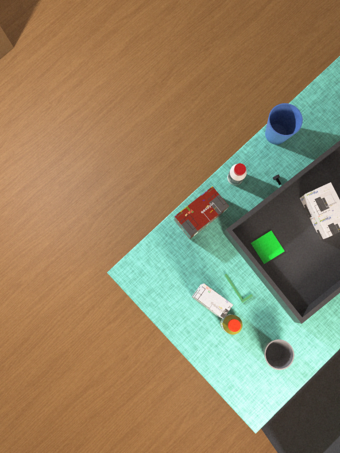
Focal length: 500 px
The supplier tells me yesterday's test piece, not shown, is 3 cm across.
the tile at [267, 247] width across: 6.6 cm
